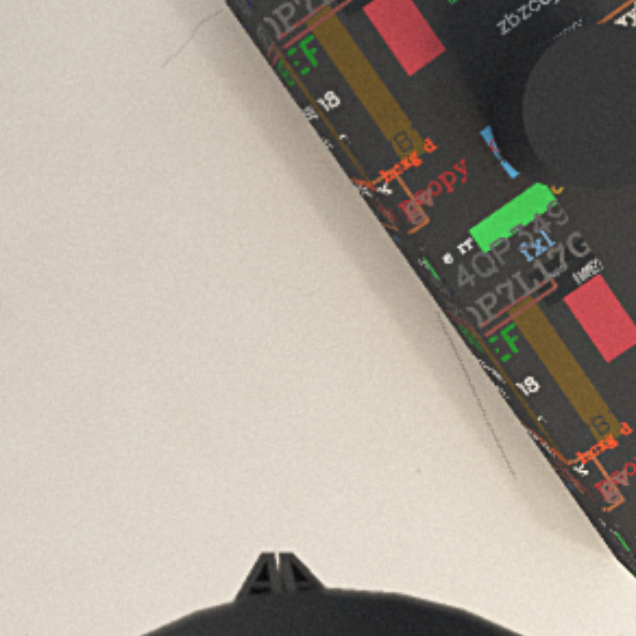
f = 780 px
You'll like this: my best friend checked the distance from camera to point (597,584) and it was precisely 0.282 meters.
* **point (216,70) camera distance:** 0.234 meters.
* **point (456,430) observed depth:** 0.266 meters.
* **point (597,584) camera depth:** 0.282 meters.
